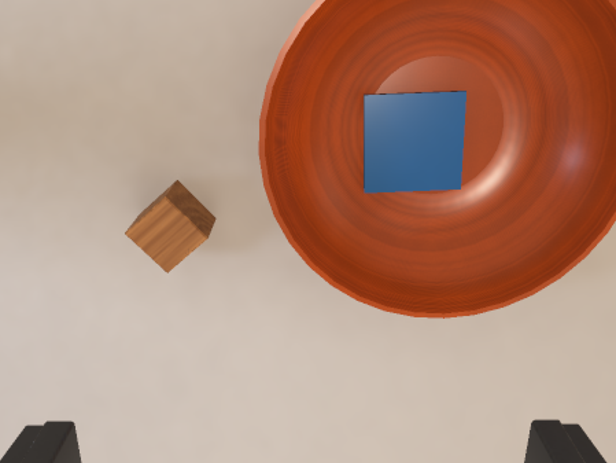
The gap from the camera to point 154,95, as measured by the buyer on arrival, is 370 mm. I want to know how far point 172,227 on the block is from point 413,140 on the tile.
about 165 mm
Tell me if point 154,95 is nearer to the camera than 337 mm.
no
